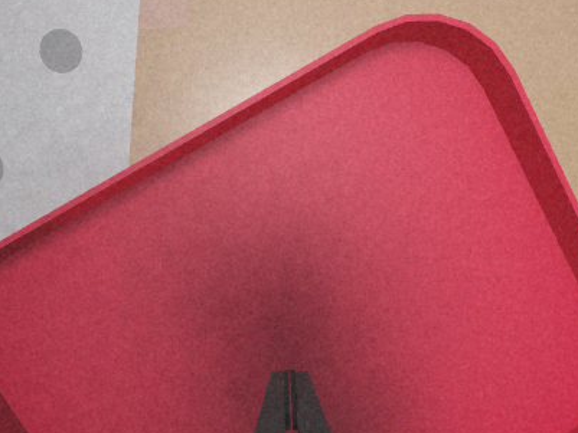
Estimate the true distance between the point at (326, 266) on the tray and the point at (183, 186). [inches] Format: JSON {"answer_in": 2.5}
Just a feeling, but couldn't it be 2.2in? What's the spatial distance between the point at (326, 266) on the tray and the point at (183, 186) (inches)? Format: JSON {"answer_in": 2.5}
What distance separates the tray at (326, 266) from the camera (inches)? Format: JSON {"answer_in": 7.2}
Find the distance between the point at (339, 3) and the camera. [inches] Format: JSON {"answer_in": 7.2}
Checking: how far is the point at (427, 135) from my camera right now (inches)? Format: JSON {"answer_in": 7.2}
